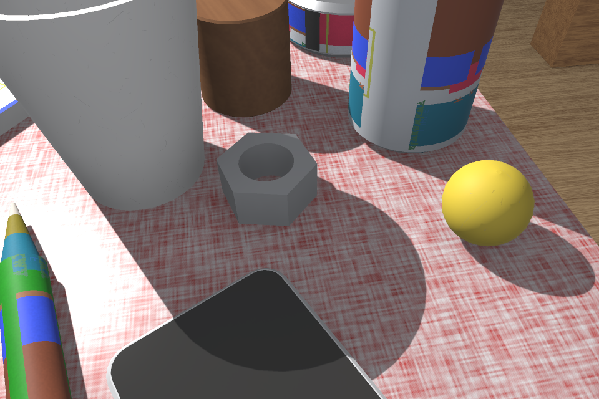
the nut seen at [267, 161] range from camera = 22 centimetres.
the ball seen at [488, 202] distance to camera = 17.2 centimetres.
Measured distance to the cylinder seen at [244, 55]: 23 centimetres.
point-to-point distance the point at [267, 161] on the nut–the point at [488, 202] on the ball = 9.9 centimetres.
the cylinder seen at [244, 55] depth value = 23 centimetres.
